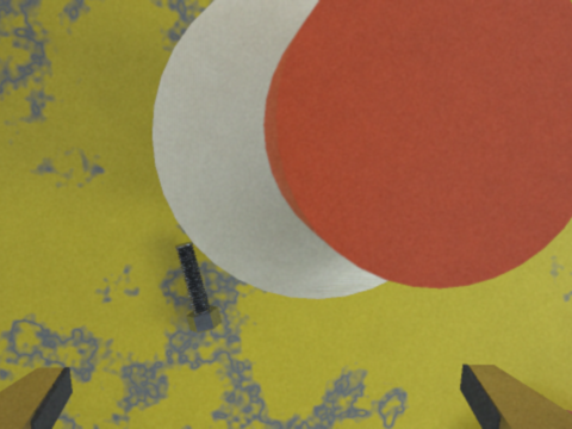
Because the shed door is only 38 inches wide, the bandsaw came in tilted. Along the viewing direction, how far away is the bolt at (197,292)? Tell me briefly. The depth of the bolt at (197,292) is 9.3 inches.
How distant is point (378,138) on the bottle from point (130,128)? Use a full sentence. A string stretched from point (378,138) on the bottle to point (130,128) would measure 8 inches.
